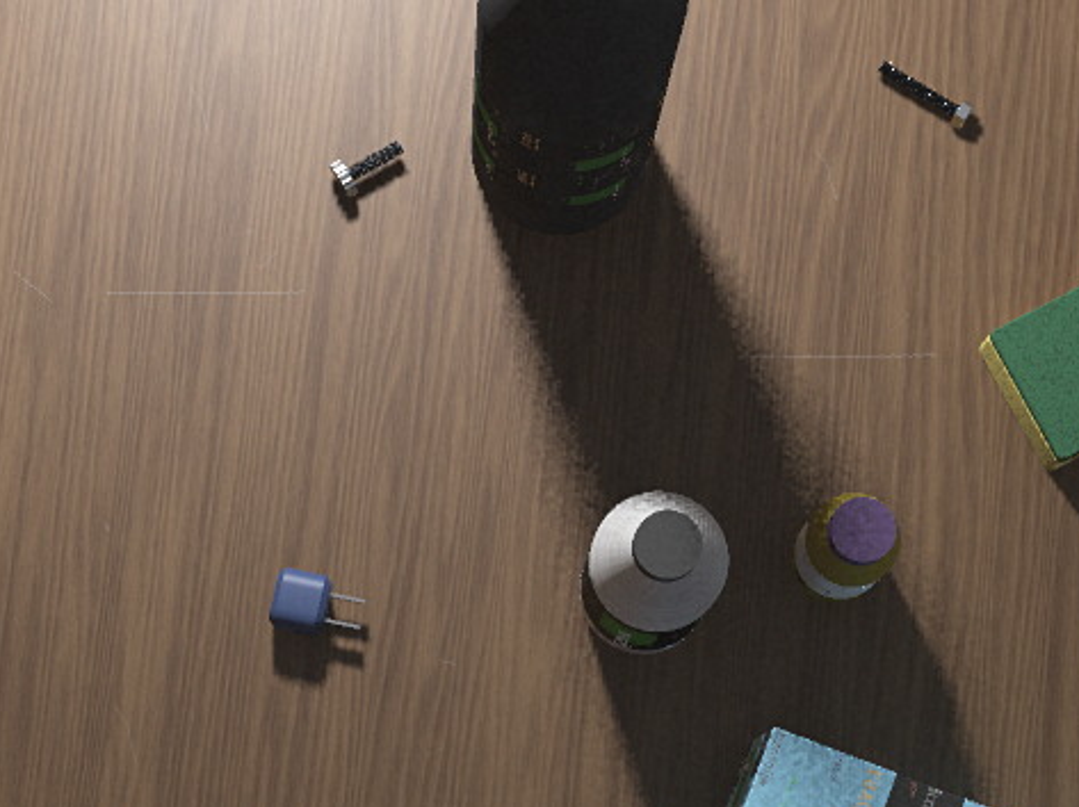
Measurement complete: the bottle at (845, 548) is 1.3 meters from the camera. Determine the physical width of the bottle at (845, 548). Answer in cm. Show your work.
Depth = 130.0 cm (from the question)
Opposite edges: (813, 516), (877, 580)
Size in the image = sqrt((877 - 813)^2 + (580 - 516)^2) = 91 px
Focal length ≈ 2820 px
Real size = depth * size in the image / focal length = 130.0 * 91 / 2820 = 4.2 cm
